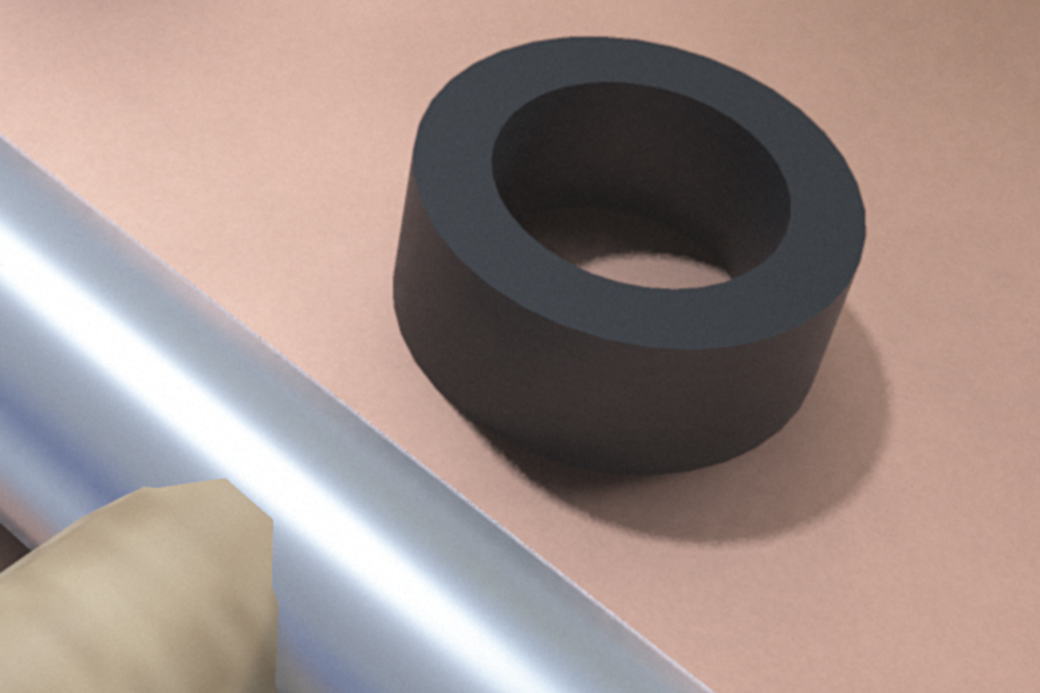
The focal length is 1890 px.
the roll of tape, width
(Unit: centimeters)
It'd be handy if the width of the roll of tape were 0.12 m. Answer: I'd estimate 4.5 centimetres.
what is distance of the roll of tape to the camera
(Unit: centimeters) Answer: 17.9 centimetres or so.
